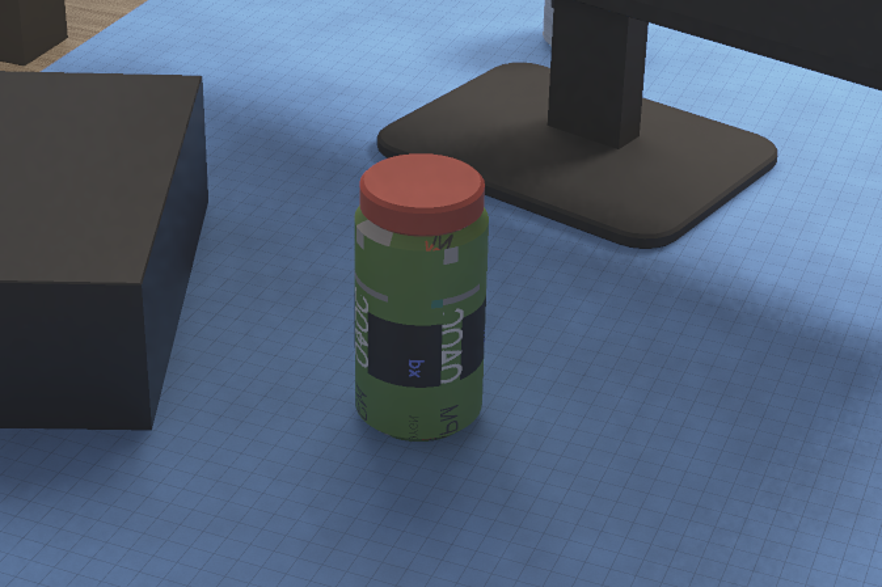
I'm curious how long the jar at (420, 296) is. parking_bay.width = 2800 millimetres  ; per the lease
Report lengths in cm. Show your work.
Distance from the camera ≈ 86.3 cm
Edges: (421, 153), (421, 440)
Apparent span = 440 − 153 = 287 px
Focal length ≈ 1800 px
Actual span = distance from the camera × apparent span / focal length = 86.3 × 287 / 1800 = 13.8 cm
